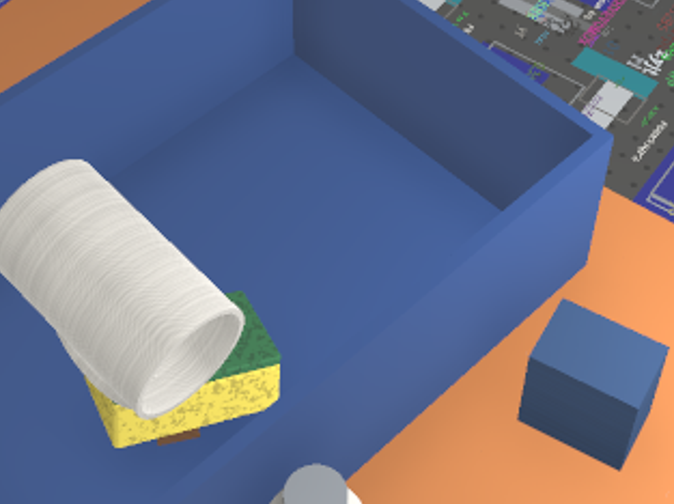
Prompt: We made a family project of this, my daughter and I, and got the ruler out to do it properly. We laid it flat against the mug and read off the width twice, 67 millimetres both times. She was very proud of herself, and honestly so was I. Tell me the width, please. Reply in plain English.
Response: 67 millimetres wide.

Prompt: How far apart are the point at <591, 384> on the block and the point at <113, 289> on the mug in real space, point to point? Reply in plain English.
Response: It comes to 265 millimetres.

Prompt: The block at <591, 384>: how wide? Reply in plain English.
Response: 67 millimetres wide.

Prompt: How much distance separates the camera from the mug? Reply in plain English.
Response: It's 696 millimetres away.

